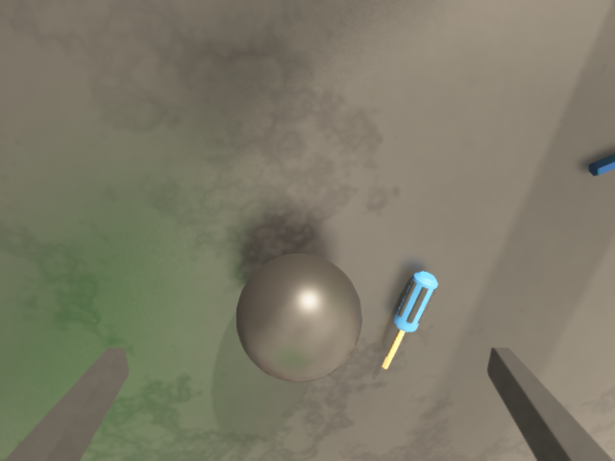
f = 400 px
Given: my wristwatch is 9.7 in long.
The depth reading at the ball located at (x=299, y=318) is 7.6 in.
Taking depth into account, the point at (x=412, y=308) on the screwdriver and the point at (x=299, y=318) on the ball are 4.1 in apart.
